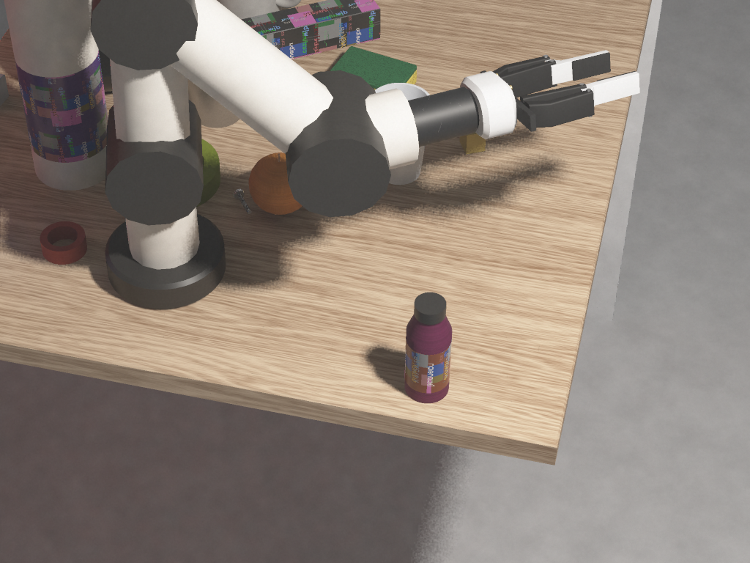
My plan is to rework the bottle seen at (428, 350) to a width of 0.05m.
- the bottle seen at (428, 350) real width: 0.04m
